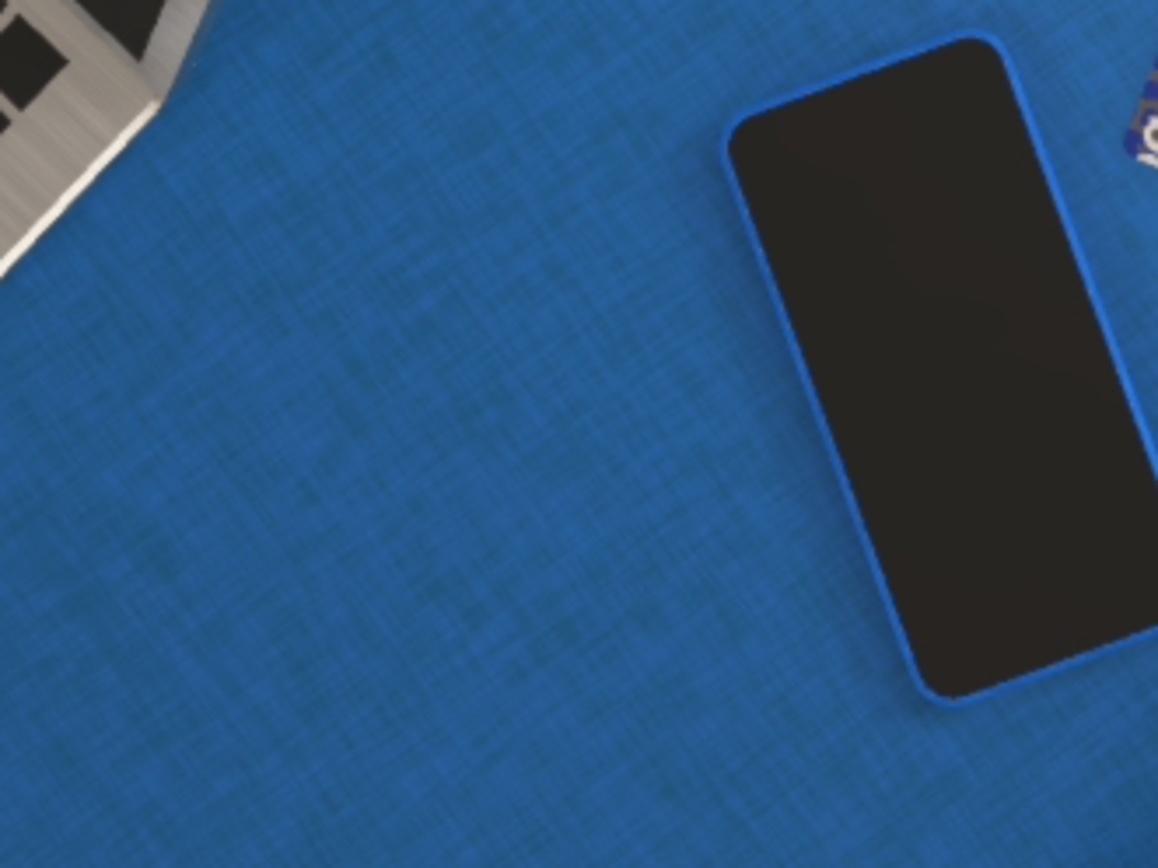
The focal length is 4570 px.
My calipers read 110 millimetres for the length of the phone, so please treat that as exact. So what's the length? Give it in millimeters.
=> 110 millimetres
